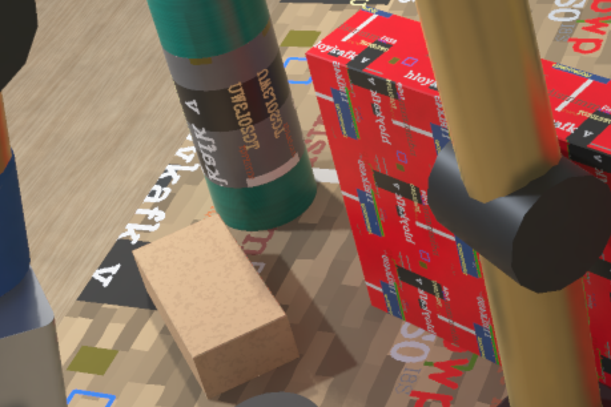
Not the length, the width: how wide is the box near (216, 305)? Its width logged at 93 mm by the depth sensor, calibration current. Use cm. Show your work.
True span: about 9.3 cm (given)
Answer: 9.3 cm
